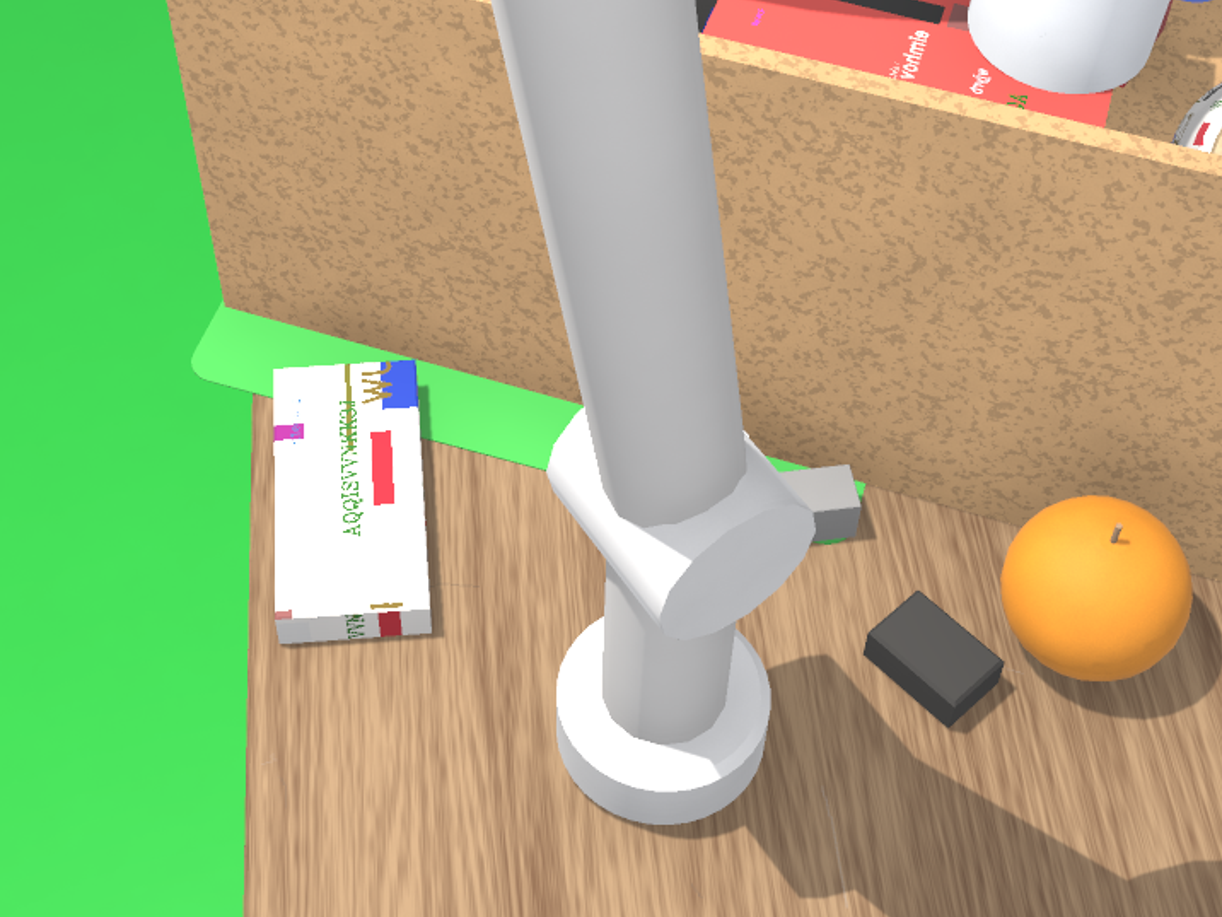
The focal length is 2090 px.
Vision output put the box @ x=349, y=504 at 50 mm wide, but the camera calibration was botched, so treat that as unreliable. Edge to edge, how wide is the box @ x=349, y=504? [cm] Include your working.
Depth ≈ 84.9 cm
Edge pixels: (275, 505), (424, 497)
Span in pixels = √((424 − 275)² + (505 − 497)²) = 149 px
Real span = depth × span in pixels / focal length = 84.9 × 149 / 2090 = 6.1 cm
